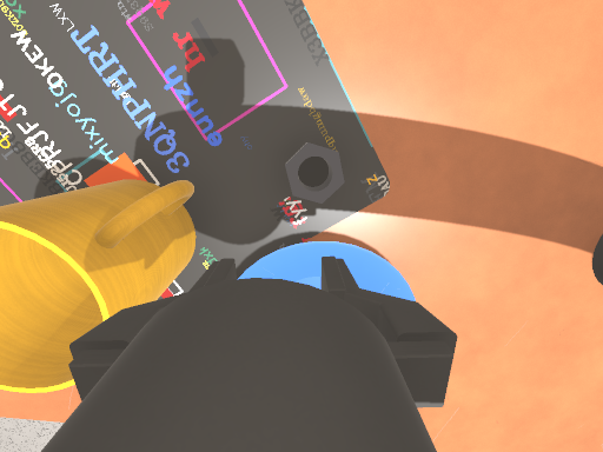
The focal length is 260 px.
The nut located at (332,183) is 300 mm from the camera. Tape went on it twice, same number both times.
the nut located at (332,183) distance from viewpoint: 300 mm.
